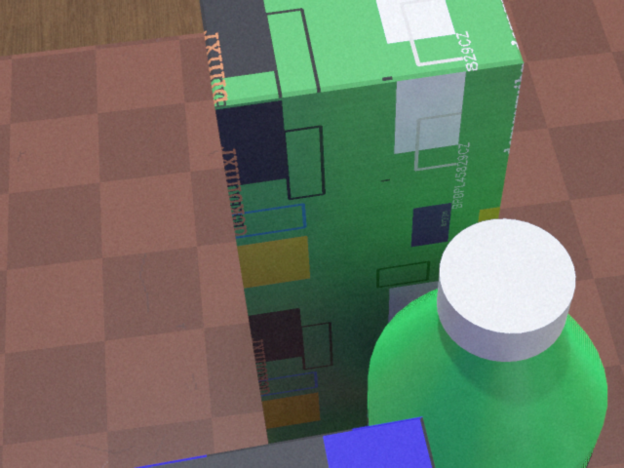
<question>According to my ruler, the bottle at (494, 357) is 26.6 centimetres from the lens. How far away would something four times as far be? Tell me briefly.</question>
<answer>That comes to 106.4 centimetres.</answer>
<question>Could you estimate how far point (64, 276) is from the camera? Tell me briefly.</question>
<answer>The depth is 47.5 centimetres.</answer>
